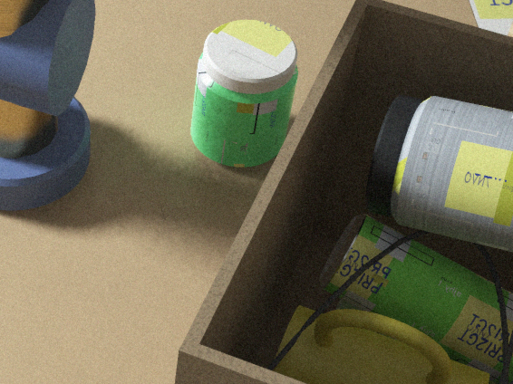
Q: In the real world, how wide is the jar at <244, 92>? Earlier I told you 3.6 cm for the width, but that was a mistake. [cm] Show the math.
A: Distance ~ 92.5 cm
Edges: (195, 87), (293, 98)
Apparent span = sqrt((293 - 195)**2 + (98 - 87)**2) = 99 px
Focal length ~ 1210 px
Physical span = distance * apparent span / focal length = 92.5 * 99 / 1210 = 7.6 cm
